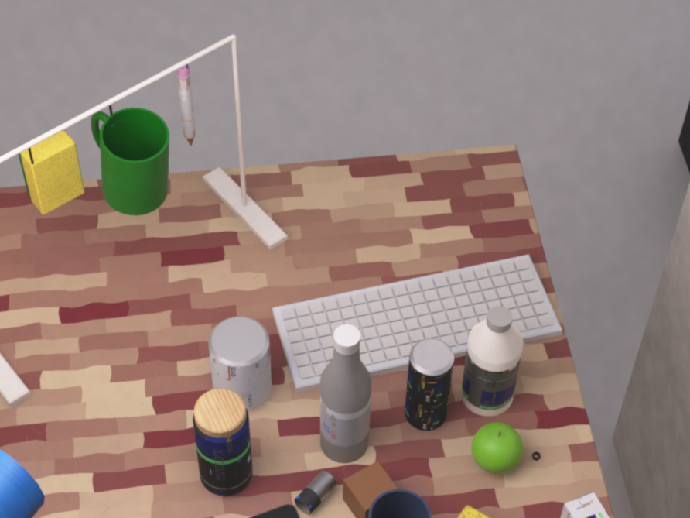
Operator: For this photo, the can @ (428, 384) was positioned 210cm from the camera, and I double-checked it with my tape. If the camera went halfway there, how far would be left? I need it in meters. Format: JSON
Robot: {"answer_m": 1.05}
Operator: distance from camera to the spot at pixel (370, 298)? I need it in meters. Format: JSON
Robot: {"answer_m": 2.33}
